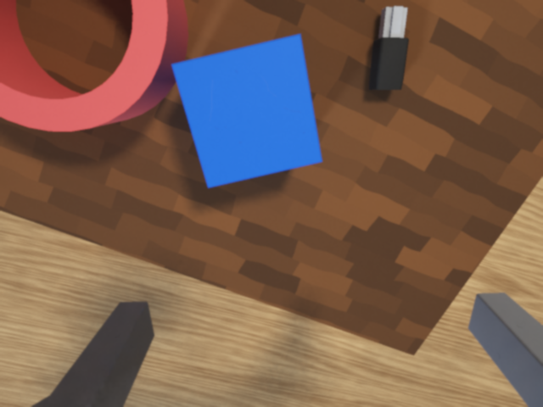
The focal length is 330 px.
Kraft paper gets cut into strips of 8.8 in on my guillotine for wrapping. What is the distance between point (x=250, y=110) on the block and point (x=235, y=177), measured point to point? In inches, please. About 1.2 in
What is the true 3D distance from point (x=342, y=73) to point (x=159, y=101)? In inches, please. About 4.3 in
